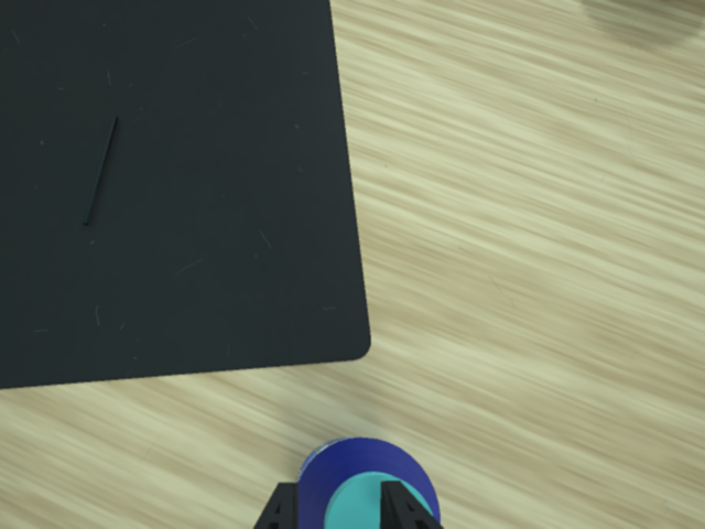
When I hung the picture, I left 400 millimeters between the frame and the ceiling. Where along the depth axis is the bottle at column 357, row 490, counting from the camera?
142 millimeters
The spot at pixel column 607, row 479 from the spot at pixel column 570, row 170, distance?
170 millimeters
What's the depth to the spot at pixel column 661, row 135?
331 millimeters
